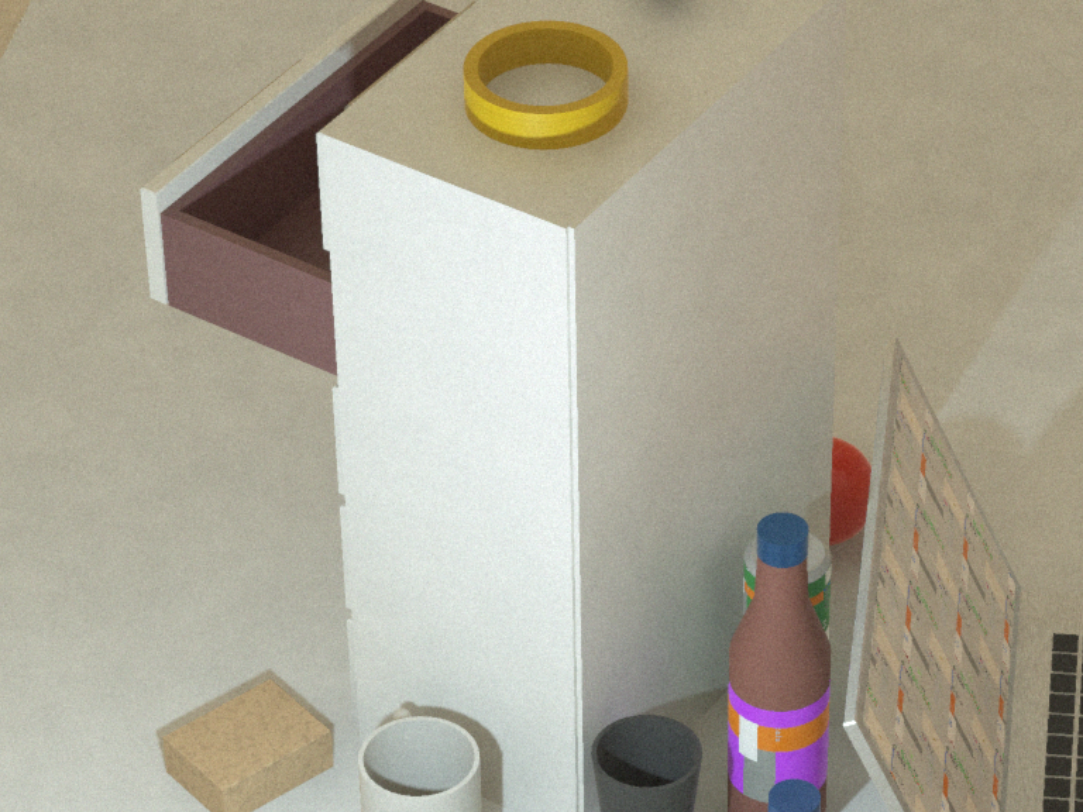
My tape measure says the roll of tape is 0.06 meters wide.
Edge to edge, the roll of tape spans 0.06 meters.
